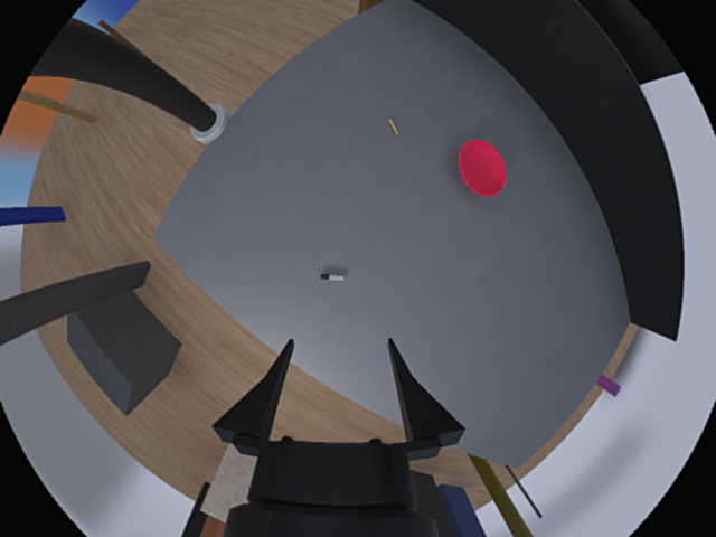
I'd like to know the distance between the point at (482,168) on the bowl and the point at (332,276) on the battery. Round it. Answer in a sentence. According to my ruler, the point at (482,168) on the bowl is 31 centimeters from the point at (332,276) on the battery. No need to estimate: it's 31 centimeters.
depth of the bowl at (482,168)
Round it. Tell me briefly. 34 centimeters.
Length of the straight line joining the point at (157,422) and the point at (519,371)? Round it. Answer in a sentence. I get 235 centimeters.
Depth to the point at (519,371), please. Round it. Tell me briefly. 42 centimeters.
